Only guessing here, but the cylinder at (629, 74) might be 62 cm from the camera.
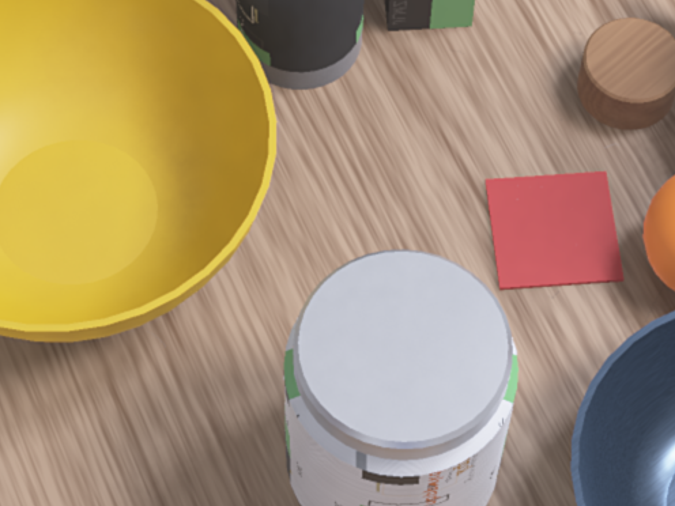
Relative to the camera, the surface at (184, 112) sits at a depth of 94 cm.
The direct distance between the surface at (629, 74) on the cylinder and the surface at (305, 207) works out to 16 cm.
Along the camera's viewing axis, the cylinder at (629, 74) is 94 cm out.
